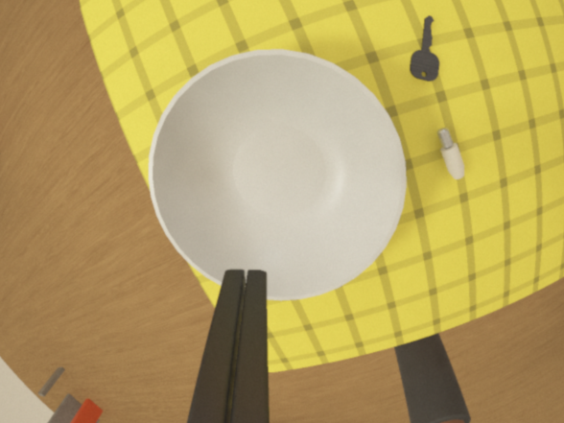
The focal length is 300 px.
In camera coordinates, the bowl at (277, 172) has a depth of 8.2 inches.
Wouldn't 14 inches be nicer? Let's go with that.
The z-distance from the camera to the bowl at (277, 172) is 8.2 inches.
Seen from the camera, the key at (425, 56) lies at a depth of 6.5 inches.
